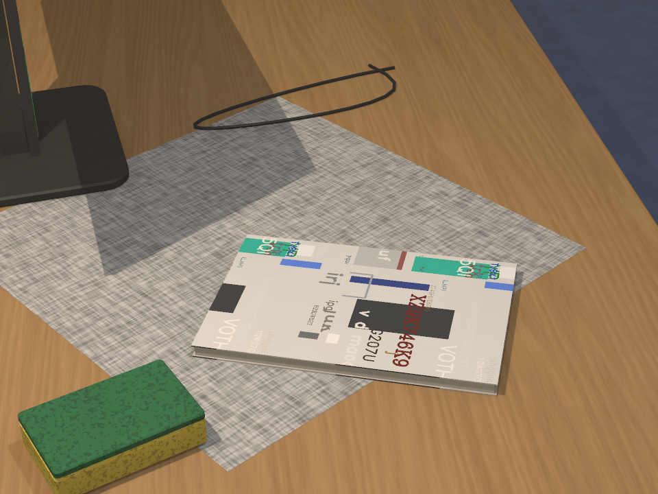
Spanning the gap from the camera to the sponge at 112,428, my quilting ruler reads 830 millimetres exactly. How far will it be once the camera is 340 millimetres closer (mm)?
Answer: 490 millimetres
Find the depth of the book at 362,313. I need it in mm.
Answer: about 963 millimetres
